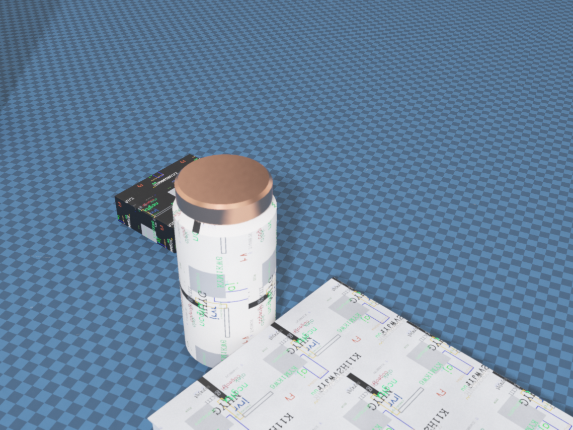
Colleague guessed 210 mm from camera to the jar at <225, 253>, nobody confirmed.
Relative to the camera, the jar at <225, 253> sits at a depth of 418 mm.
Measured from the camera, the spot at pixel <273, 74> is 866 mm away.
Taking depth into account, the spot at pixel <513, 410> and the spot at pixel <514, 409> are 1 mm apart.
